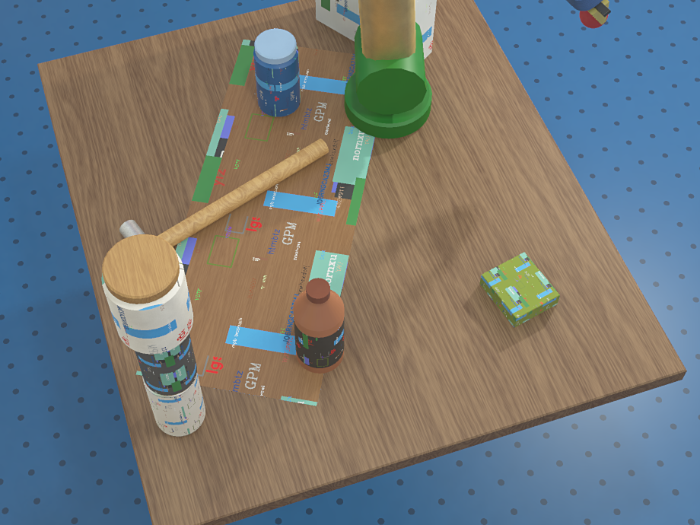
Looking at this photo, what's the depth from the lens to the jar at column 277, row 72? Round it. 1.7 m
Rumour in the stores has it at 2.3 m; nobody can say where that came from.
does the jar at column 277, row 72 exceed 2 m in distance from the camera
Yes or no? no
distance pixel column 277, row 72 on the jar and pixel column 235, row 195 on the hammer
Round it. 0.2 m
